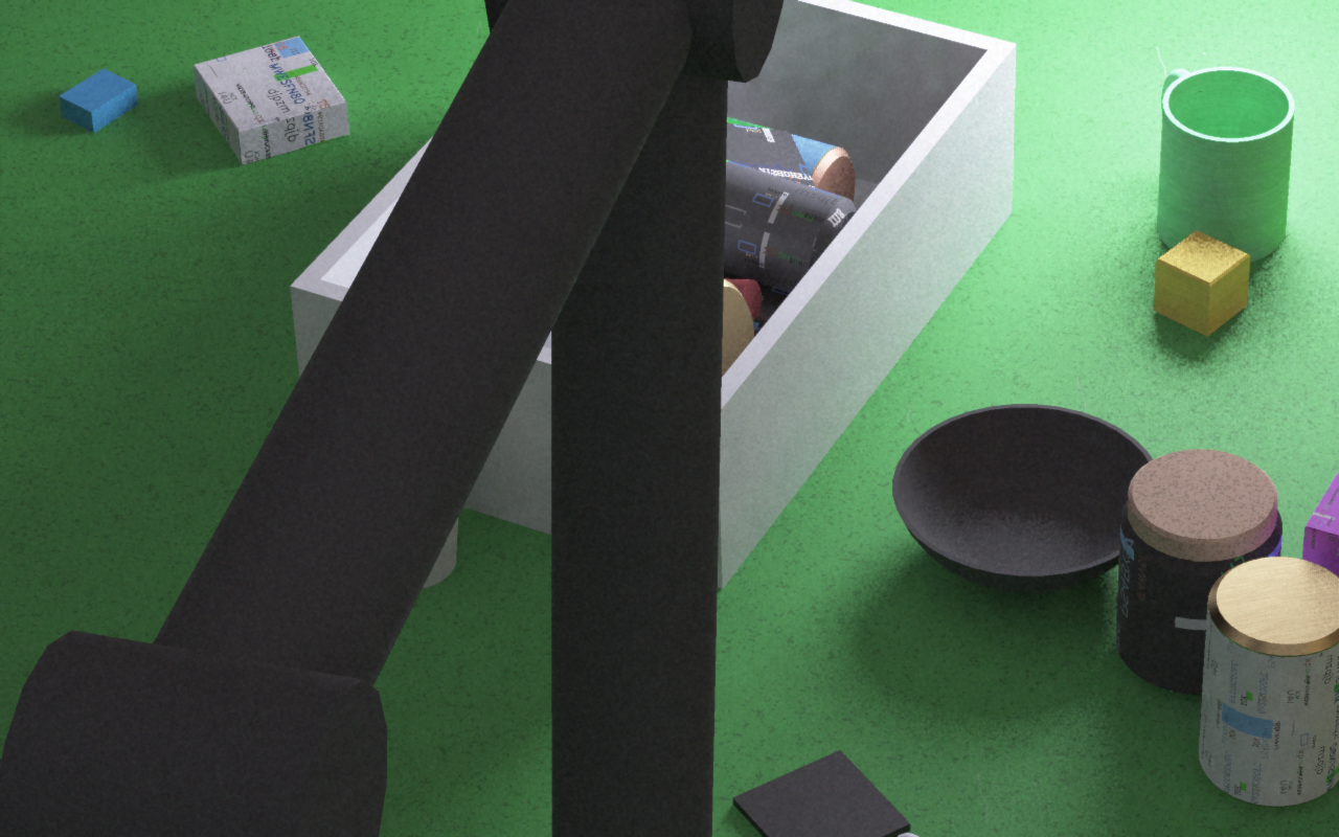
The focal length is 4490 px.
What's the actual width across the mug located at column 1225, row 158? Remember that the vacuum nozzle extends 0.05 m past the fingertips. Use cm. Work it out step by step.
Depth ≈ 260.3 cm
Opposite edges: (1160, 158), (1290, 167)
Apparent size = √((1290 - 1160)² + (167 - 158)²) = 130 px
Actual size = depth · apparent size / focal length = 260.3 · 130 / 4490 = 7.5 cm
